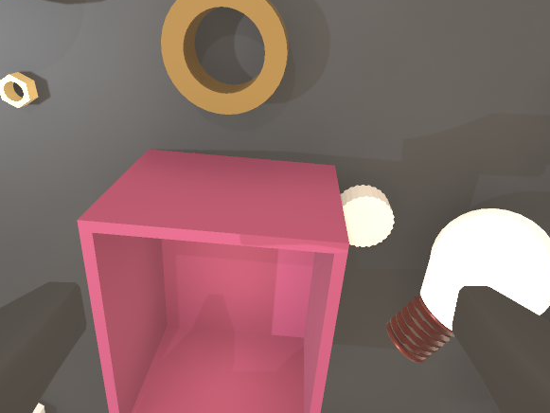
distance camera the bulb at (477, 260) about 168mm
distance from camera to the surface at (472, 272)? about 169mm
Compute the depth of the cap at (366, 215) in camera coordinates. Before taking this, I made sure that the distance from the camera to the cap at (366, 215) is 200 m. That 200 m doesn't fit this picture. I'd estimate 196mm.
